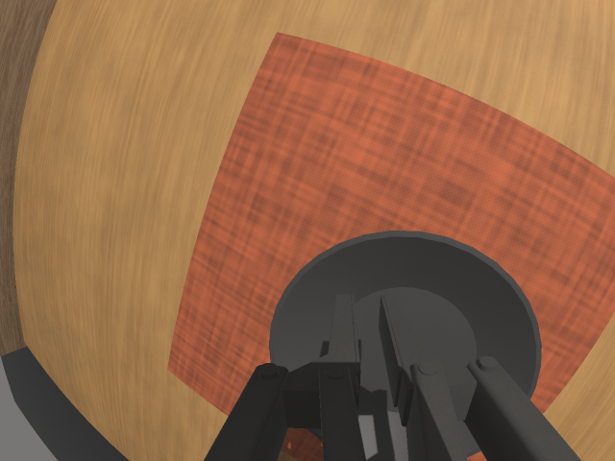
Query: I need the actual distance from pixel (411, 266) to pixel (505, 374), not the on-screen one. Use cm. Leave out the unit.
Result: 10.1
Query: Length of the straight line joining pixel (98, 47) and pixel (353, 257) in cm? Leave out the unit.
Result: 33.8
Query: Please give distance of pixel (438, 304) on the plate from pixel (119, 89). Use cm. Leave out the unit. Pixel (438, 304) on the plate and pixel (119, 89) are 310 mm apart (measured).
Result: 31
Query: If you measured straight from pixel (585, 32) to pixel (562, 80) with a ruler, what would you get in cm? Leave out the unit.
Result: 4
